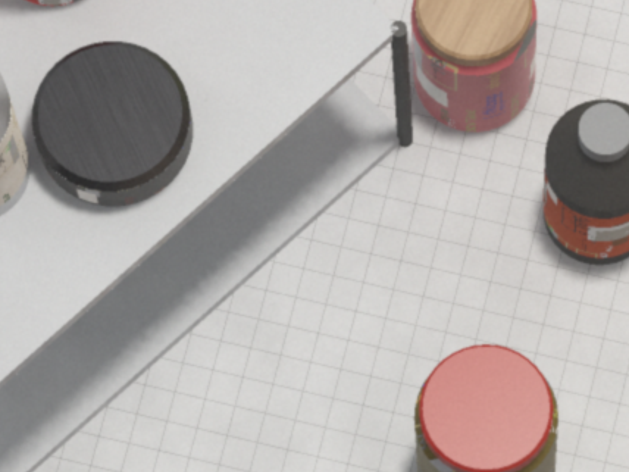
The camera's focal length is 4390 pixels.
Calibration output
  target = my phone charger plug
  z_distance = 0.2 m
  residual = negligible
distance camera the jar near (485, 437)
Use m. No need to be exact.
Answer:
2.4
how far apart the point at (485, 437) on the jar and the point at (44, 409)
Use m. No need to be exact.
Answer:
0.3
